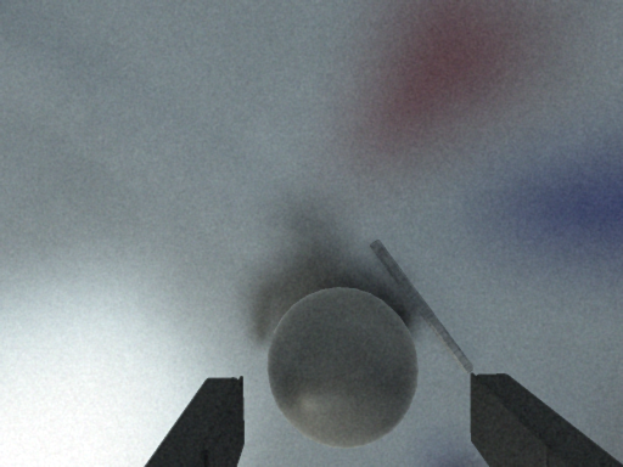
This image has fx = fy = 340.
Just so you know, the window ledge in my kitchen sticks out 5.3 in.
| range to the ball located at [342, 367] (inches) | 4.1 |
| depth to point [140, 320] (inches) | 6.3 |
